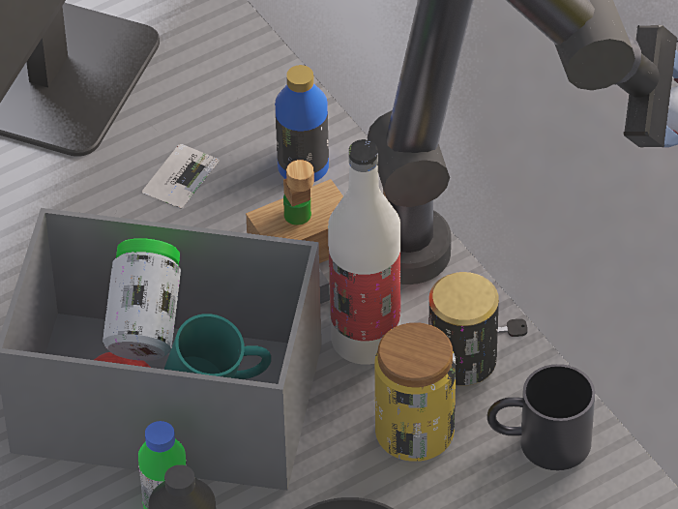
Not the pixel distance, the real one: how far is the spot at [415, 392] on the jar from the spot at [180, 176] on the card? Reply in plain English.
It comes to 0.5 metres.
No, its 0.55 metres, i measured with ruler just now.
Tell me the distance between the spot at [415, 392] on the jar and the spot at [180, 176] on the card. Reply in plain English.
Using the given value, 0.55 metres.
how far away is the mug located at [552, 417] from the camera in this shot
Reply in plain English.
That's 3.7 metres.
